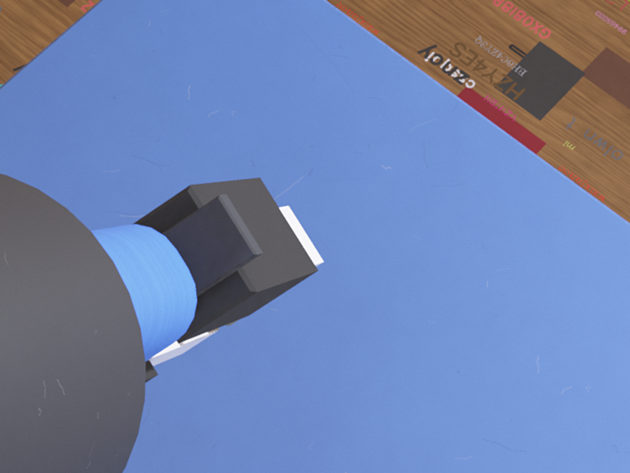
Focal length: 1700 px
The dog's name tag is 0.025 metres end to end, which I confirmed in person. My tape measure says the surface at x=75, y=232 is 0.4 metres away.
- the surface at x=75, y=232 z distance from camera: 0.4 metres
